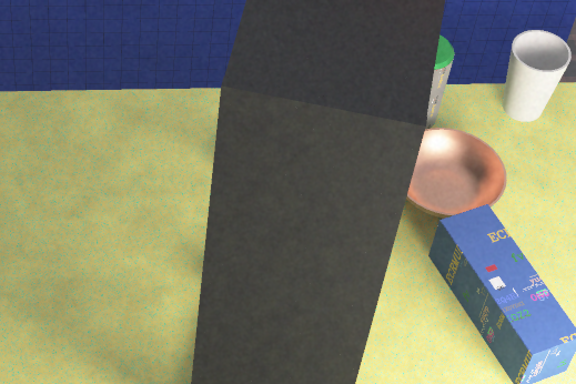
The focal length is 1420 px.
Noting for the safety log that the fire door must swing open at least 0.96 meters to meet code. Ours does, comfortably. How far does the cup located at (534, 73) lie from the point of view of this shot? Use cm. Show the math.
Actual size ≈ 11.5 cm
Endpoints: (509, 115), (550, 33)
Size in pixels = √((550 − 509)² + (115 − 33)²) = 92 px
Distance from the camera = focal length × actual size / size in pixels = 1420 × 11.5 / 92 = 177.5 cm
